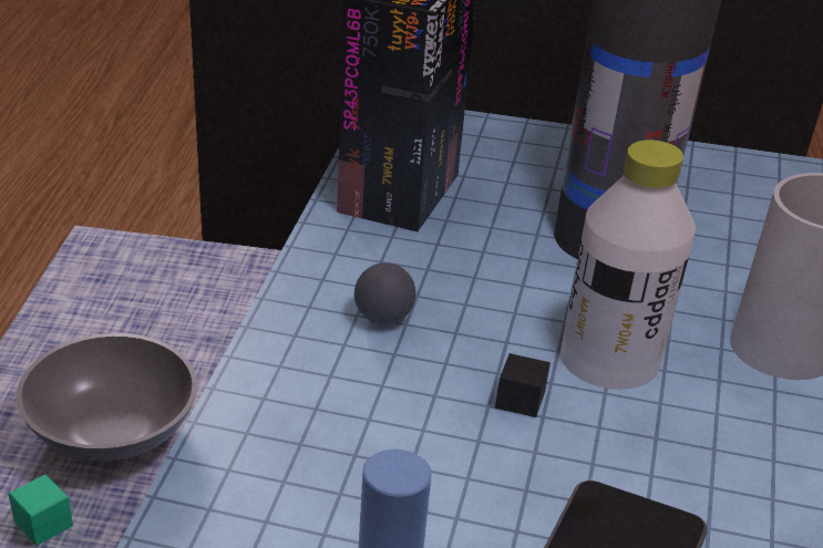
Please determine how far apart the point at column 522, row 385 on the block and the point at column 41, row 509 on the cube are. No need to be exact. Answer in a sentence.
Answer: Measured in 3D, the distance from the point at column 522, row 385 on the block to the point at column 41, row 509 on the cube is 29 cm.
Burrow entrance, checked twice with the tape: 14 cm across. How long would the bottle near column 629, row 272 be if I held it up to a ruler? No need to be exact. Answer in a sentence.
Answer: The span of the bottle near column 629, row 272 along its longest direction is 15 cm.
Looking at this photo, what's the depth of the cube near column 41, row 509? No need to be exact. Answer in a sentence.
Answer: The cube near column 41, row 509 is at a depth of 65 cm.
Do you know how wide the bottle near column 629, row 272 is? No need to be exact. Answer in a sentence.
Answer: The width across the bottle near column 629, row 272 works out to 6 cm.
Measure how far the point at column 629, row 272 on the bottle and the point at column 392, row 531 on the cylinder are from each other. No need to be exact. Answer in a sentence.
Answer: Measured point to point, the point at column 629, row 272 on the bottle and the point at column 392, row 531 on the cylinder are 23 cm apart.
